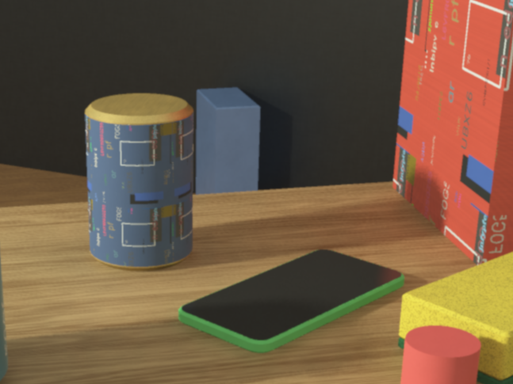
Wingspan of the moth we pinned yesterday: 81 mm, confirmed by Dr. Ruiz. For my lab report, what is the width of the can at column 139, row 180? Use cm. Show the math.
Distance from the camera ≈ 73.0 cm
Edges: (87, 182), (192, 182)
Span in the image = 192 − 87 = 105 px
Focal length ≈ 1060 px
True span = distance from the camera × span in the image / focal length = 73.0 × 105 / 1060 = 7.2 cm
